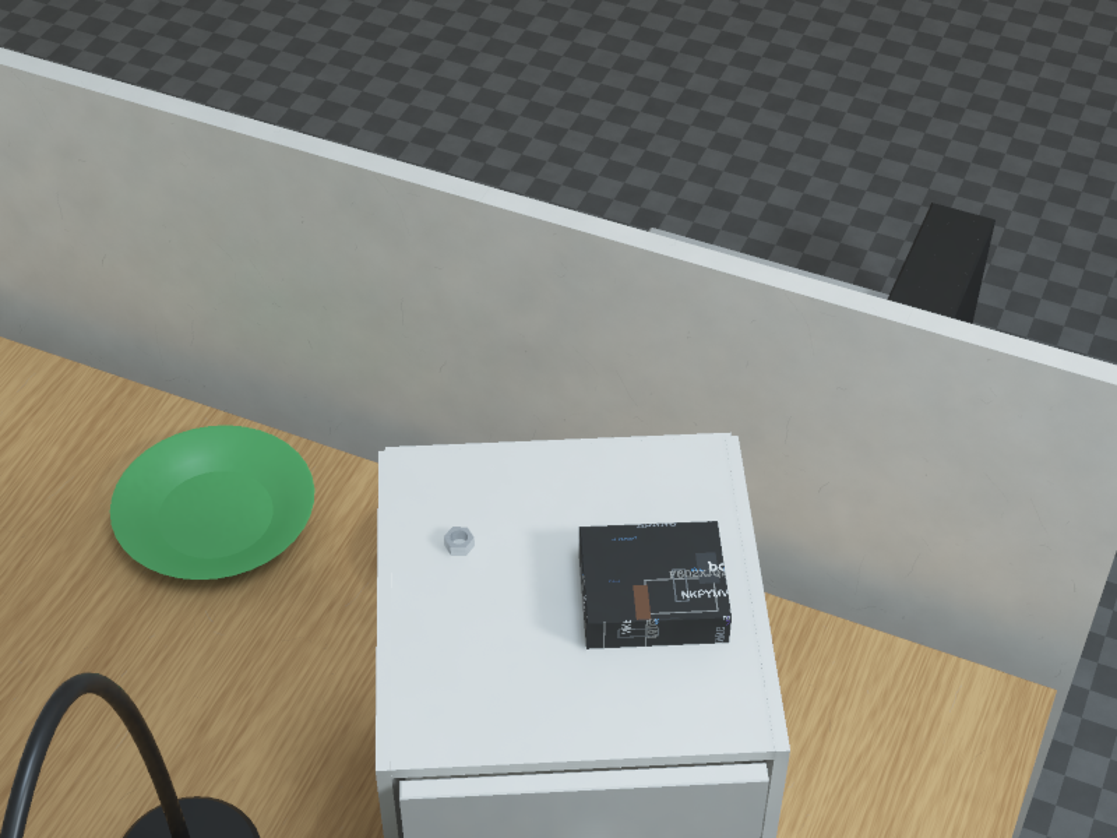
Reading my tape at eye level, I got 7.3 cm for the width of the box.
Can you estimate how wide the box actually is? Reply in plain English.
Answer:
7.3 cm wide.
